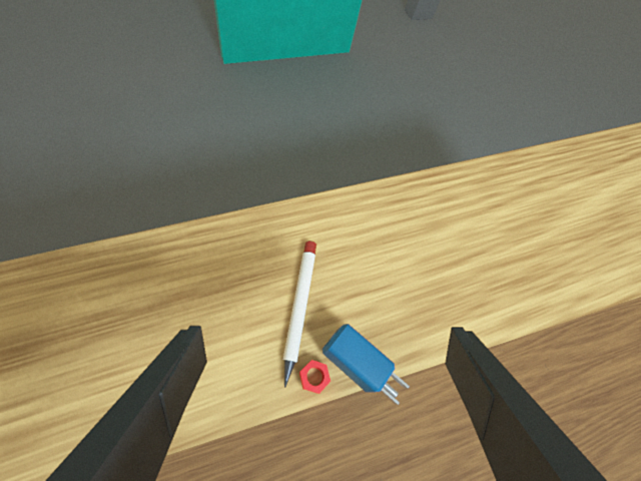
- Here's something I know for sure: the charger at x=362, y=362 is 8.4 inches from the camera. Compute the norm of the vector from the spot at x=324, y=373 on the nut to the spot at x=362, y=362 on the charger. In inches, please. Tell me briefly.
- Straight line: 1.2 inches.
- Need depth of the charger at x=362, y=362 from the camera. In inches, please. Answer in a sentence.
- The depth is 8.4 inches.
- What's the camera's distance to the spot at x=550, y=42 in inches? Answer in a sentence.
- The camera is 79.3 inches from the spot at x=550, y=42.
